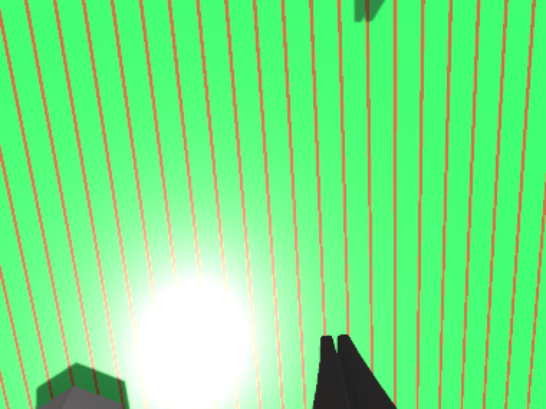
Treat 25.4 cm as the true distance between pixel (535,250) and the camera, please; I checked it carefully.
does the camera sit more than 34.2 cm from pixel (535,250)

No

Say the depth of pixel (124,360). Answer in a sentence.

The camera is 26.7 cm from pixel (124,360).

